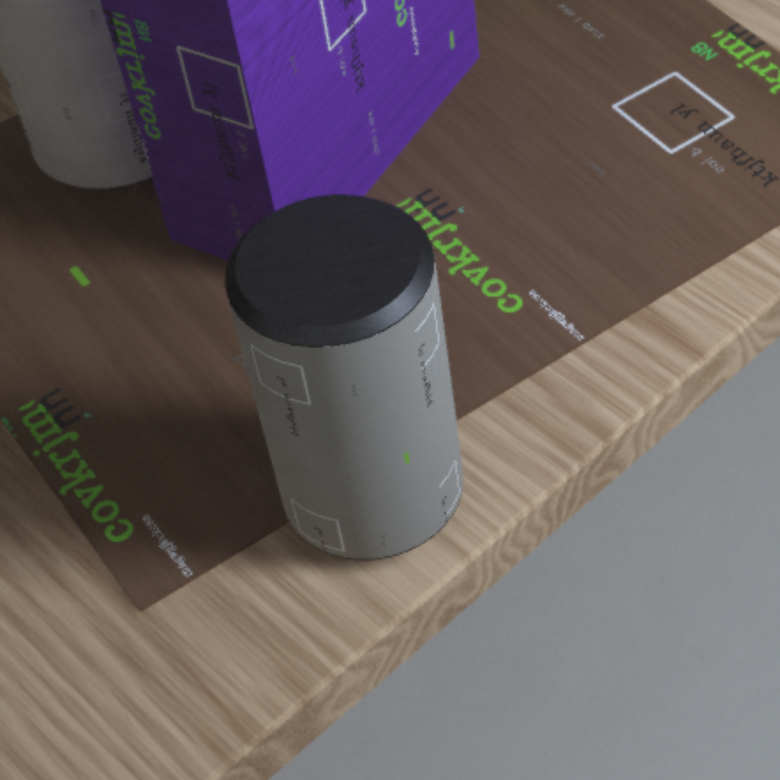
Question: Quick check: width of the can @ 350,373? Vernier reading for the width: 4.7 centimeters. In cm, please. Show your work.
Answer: True size: about 4.7 cm (given)
No estimate is needed, so the answer is 4.7 cm.
